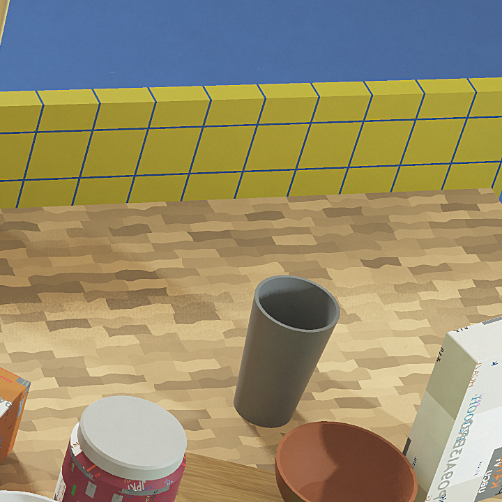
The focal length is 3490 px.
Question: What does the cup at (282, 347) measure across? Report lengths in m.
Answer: 0.06 metres.

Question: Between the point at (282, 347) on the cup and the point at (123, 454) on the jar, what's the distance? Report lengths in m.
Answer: 0.23 metres.

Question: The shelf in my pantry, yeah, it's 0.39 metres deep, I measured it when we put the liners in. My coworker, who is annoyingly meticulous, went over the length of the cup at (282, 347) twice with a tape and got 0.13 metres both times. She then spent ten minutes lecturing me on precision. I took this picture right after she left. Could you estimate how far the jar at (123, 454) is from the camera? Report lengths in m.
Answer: 2.71 metres.

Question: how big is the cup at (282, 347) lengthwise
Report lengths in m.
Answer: 0.13 metres.

